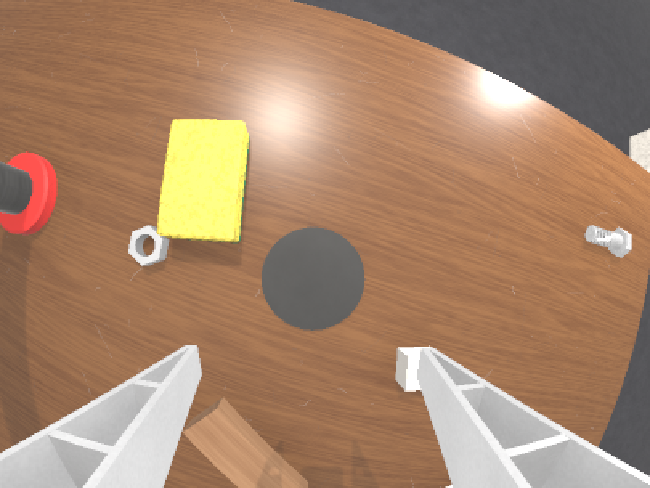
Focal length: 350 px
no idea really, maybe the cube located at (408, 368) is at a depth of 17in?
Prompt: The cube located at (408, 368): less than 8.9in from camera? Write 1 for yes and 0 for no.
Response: 0

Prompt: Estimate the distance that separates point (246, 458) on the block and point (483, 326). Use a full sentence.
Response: Point (246, 458) on the block and point (483, 326) are 10.2in apart.

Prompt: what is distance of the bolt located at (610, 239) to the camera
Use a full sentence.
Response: The camera depth at the bolt located at (610, 239) is 12.6in.

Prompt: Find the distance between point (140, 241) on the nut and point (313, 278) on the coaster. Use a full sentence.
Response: Going straight from point (140, 241) on the nut to point (313, 278) on the coaster covers 6.4in.

